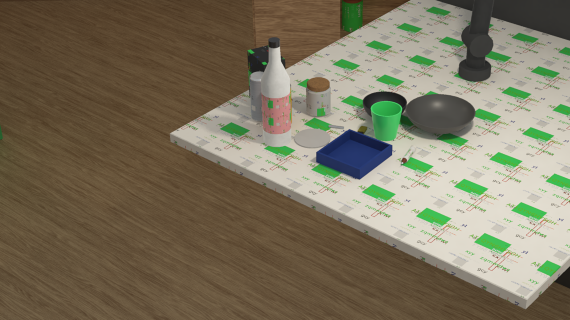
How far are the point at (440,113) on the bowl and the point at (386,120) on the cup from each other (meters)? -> 0.23 m
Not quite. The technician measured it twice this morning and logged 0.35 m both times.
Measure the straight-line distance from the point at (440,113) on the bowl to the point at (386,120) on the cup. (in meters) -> 0.35 m
